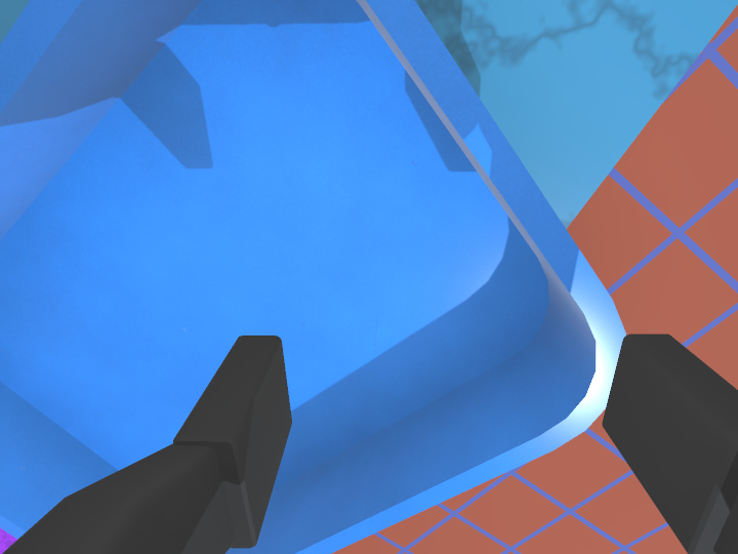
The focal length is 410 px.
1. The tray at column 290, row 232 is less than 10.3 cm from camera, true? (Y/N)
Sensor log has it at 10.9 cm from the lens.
N
